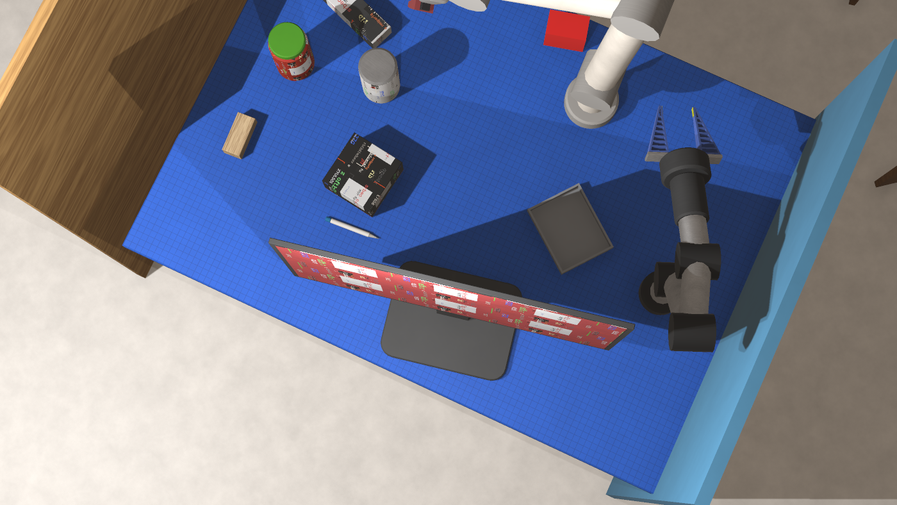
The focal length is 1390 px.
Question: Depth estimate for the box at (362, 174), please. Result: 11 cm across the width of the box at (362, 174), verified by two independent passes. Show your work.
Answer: True size ≈ 11.0 cm (given)
Edge pixels: (337, 158), (389, 191)
Size in the image = sqrt((389 - 337)^2 + (191 - 158)^2) = 62 px
Depth = focal length * true size / size in the image = 1390 * 11.0 / 62 = 246.6 cm
